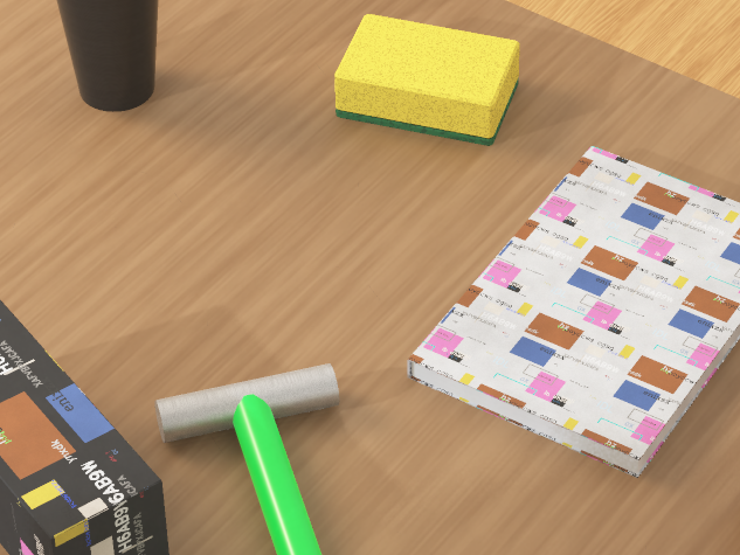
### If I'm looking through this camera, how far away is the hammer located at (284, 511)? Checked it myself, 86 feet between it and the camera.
I think there's been a mix-up: it looks like 5 feet, not 86 feet.

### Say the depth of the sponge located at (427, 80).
Maybe 6 feet.

